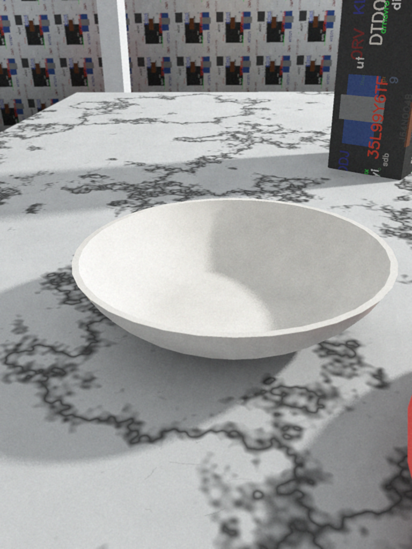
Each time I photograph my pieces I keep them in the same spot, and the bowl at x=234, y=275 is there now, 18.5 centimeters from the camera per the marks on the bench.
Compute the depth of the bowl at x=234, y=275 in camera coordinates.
18.5 centimeters
